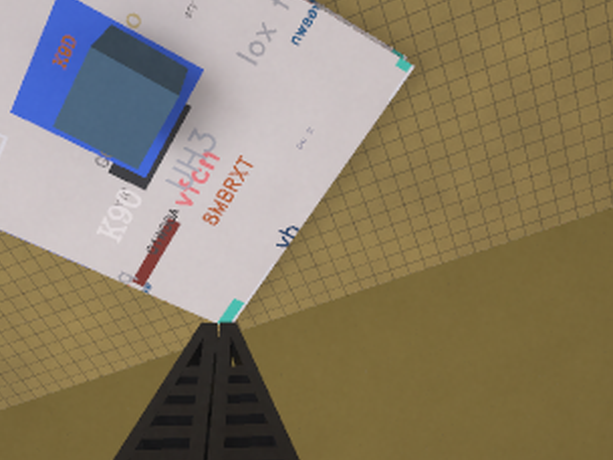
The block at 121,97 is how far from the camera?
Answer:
about 214 millimetres
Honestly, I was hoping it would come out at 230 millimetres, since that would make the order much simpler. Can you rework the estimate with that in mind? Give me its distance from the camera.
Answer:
about 214 millimetres
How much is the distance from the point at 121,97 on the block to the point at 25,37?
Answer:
about 58 millimetres
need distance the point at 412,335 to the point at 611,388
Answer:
about 480 millimetres
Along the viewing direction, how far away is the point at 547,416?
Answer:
about 1413 millimetres
